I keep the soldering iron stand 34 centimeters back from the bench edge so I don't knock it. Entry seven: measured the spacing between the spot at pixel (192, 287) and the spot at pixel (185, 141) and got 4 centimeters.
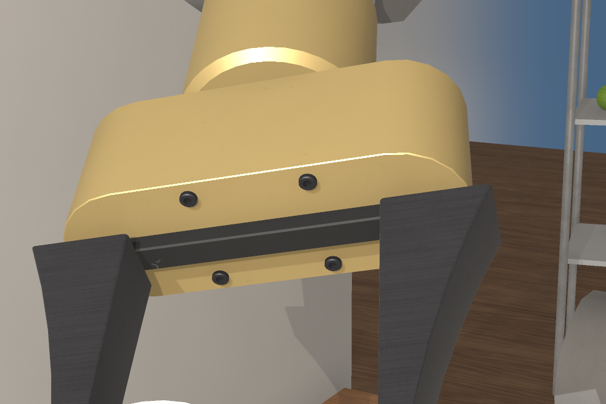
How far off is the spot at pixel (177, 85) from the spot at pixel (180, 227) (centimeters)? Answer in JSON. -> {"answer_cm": 33}
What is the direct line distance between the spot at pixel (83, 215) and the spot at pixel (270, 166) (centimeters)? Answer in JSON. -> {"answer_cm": 5}
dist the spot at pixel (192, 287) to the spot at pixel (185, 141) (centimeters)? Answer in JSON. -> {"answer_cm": 4}
